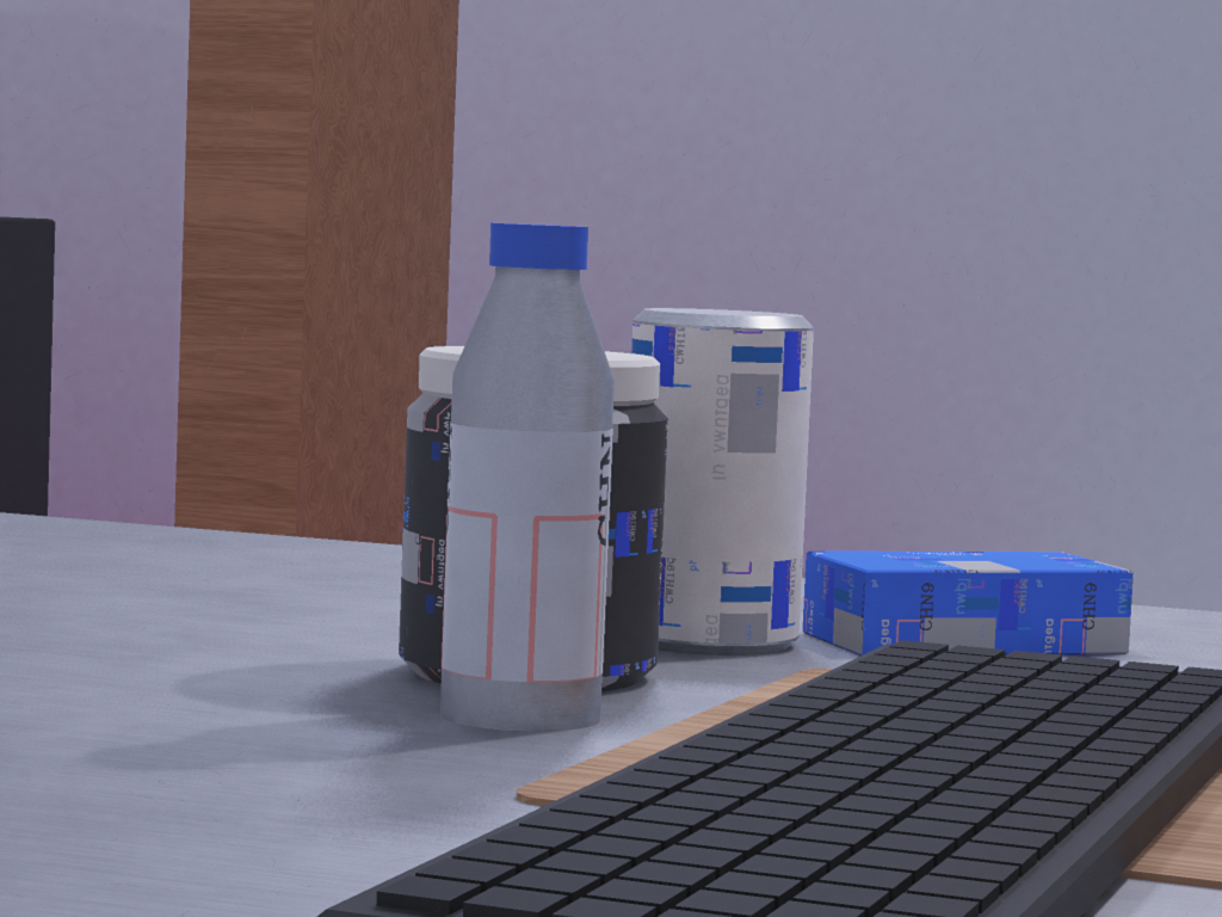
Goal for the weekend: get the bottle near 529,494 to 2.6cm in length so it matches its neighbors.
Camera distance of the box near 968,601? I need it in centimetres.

107.9cm.

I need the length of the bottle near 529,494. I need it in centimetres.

15.2cm.

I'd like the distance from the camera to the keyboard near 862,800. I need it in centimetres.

70.5cm.

